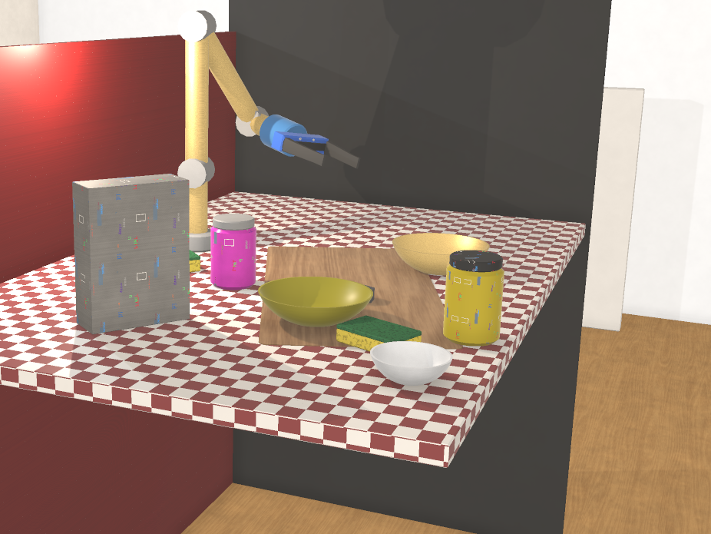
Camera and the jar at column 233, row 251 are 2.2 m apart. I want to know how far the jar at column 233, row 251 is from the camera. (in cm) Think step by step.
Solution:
Depth ≈ 220.0 cm (as stated)
Answer: 220.0 cm
